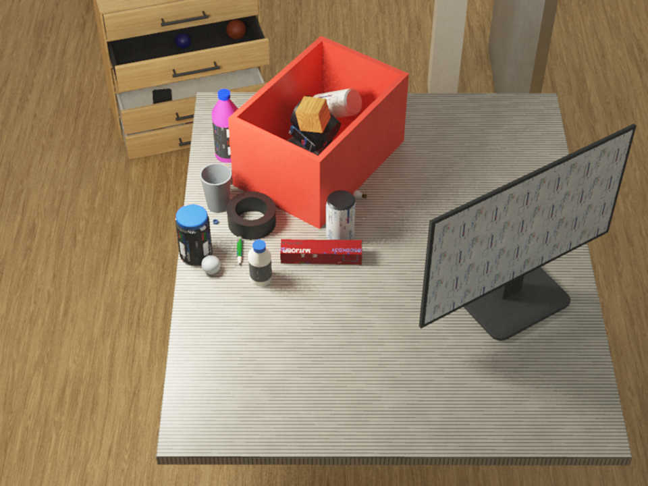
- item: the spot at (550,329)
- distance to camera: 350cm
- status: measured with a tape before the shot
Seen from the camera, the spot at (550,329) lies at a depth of 350cm.
